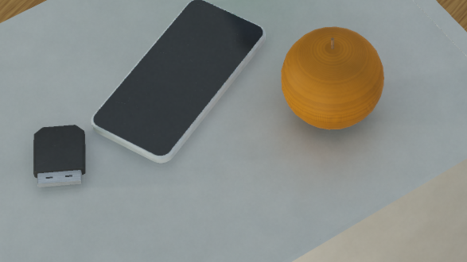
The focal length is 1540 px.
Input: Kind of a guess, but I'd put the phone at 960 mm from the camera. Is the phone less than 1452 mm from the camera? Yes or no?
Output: yes
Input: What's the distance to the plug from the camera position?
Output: 1139 mm
